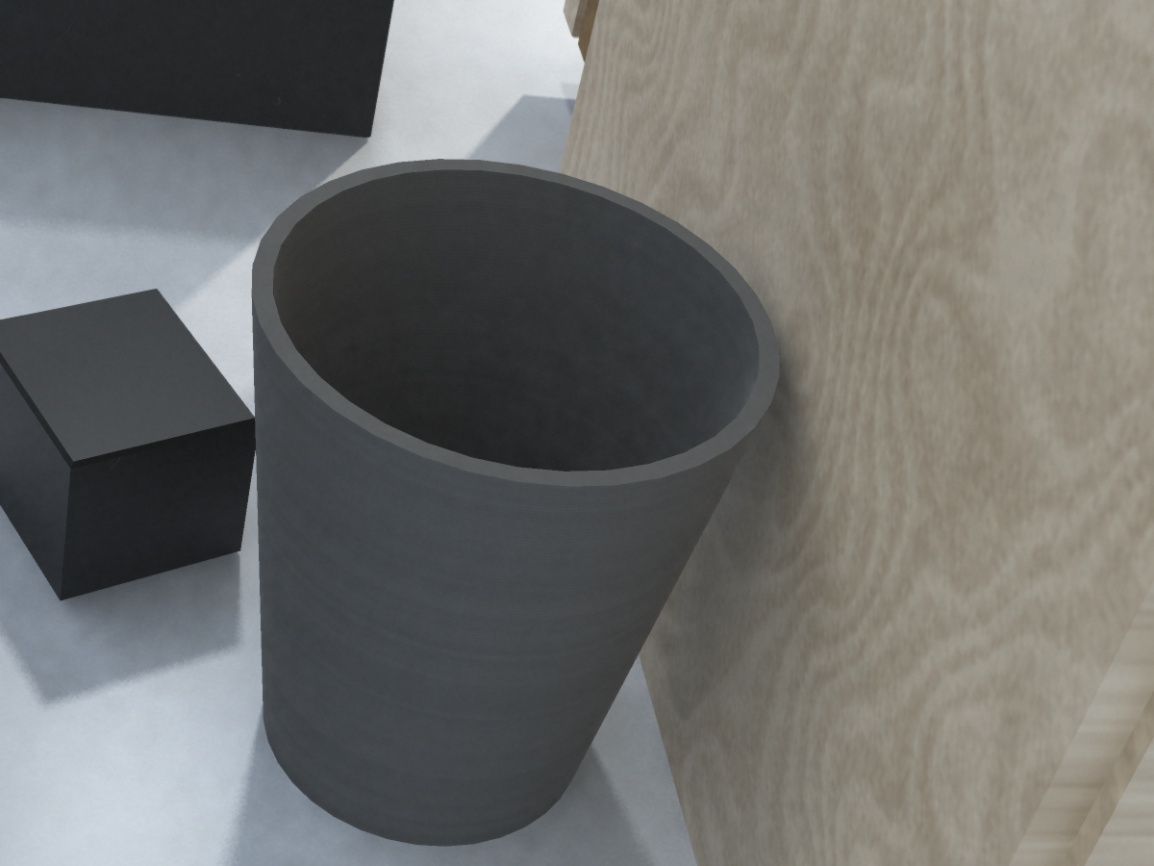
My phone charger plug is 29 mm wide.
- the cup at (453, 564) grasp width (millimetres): 68
